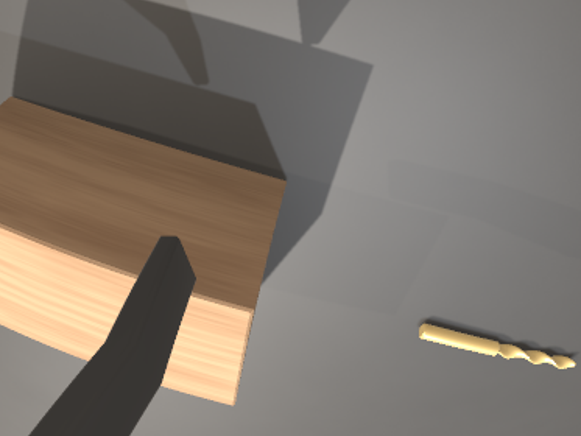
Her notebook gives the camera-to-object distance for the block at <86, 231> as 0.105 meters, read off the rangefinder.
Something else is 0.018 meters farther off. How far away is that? 0.123 meters
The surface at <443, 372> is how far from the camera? 0.188 meters
